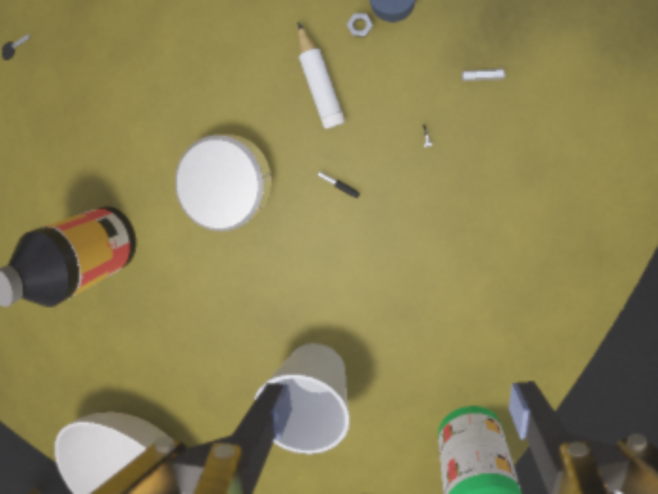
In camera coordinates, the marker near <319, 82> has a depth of 14.9 in.
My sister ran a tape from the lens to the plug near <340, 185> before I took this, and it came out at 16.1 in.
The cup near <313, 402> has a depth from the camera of 18 in.
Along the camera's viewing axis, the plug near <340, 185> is 16.1 in out.
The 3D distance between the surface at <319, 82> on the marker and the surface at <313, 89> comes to 0.3 in.
